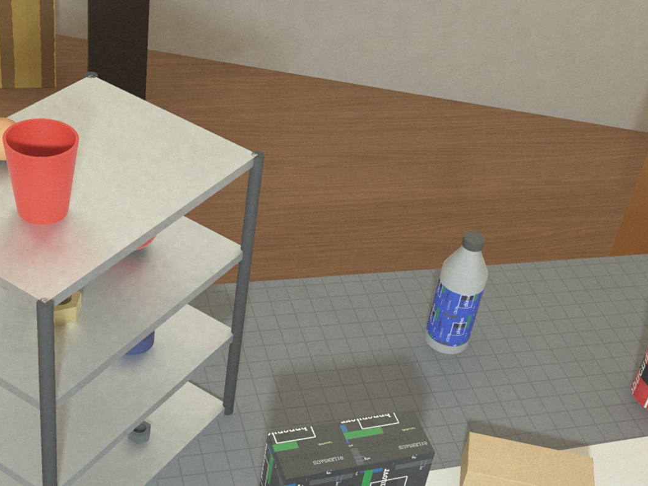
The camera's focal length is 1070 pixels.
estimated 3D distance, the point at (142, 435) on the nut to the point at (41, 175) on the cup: 458 millimetres
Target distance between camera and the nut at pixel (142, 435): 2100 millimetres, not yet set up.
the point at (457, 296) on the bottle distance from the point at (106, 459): 520 millimetres
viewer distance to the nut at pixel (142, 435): 1322 millimetres
